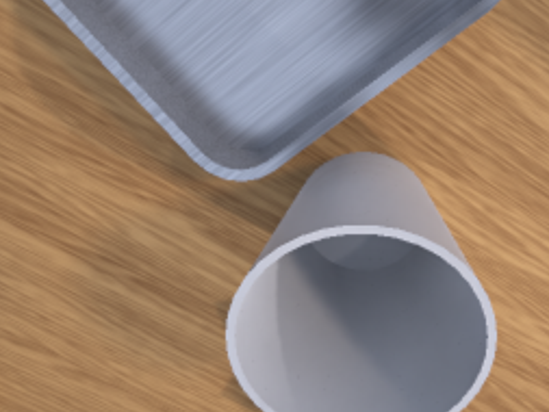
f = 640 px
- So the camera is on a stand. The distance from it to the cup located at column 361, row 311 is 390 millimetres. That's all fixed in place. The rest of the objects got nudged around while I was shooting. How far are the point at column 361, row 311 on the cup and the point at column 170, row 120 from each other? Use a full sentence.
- From the point at column 361, row 311 on the cup to the point at column 170, row 120 it is 159 millimetres.
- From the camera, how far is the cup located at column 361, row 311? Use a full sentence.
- The depth of the cup located at column 361, row 311 is 390 millimetres.
